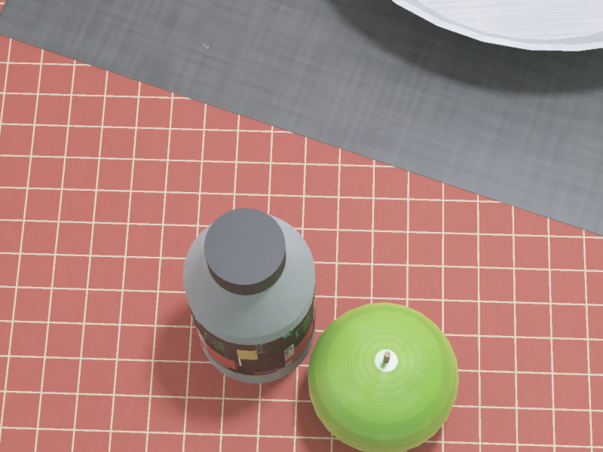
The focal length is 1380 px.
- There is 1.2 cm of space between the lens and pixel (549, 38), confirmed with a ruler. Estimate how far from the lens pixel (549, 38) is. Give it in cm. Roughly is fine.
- That 1.2 cm doesn't fit this picture. I'd estimate 65 cm.
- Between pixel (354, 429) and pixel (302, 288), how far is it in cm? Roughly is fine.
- Roughly 6 cm.
